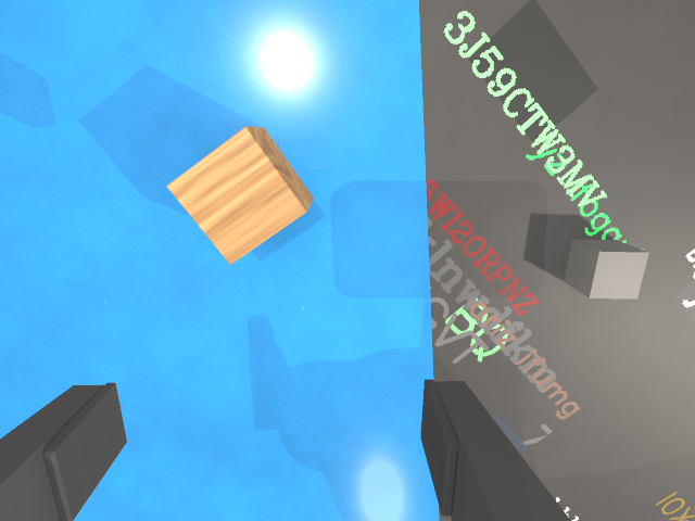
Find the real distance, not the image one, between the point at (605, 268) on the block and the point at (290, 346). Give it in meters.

That's roughly 0.151 m.

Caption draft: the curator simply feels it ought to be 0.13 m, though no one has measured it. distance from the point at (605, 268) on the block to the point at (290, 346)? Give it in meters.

Around 0.151 m, point to point.

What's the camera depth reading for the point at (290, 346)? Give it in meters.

I'd say 0.211 m.

